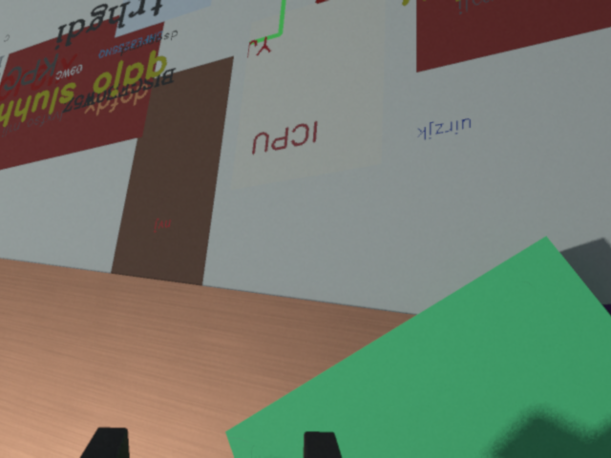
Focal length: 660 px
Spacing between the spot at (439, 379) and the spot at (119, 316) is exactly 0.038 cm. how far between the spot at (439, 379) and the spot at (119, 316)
That 0.038 cm doesn't fit this picture. I'd estimate 11.5 cm.
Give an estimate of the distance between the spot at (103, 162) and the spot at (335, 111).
Around 10.1 cm
